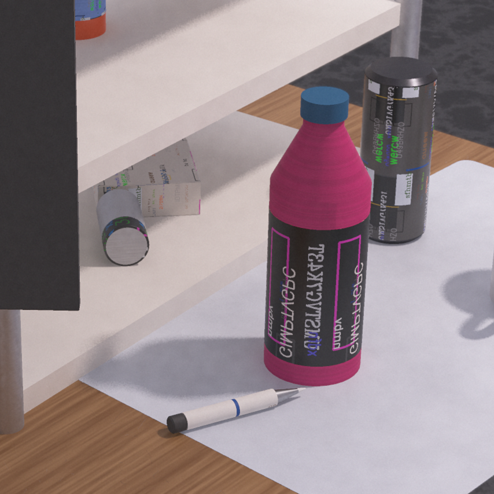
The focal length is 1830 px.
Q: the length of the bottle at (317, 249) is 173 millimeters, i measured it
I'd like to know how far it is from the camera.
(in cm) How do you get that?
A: True size = 17.3 cm (from the question)
Edge pixels: (312, 386), (324, 86)
Apparent size = √((324 − 312)² + (386 − 86)²) = 300 px
Distance = focal length × true size ÷ apparent size = 1830 × 17.3 ÷ 300 = 105.5 cm
